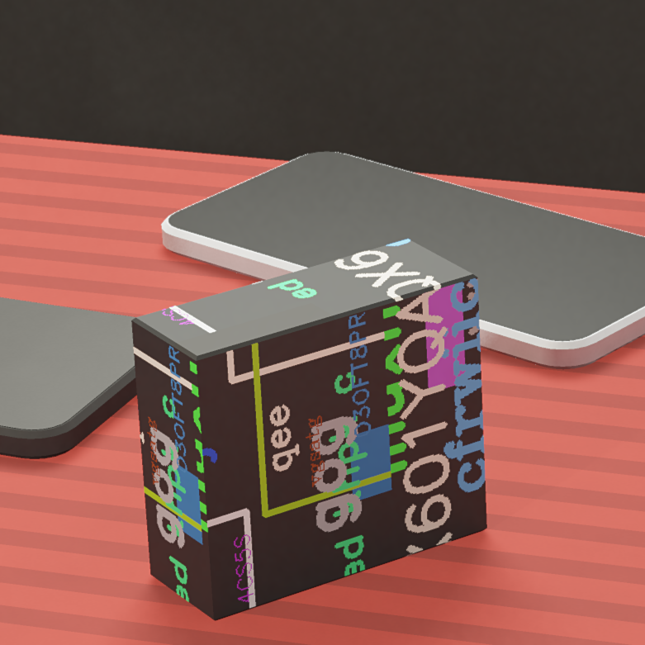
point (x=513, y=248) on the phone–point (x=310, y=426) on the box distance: 198 mm
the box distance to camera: 946 mm
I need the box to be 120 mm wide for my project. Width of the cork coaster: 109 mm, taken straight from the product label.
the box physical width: 84 mm
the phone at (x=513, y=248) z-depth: 1133 mm
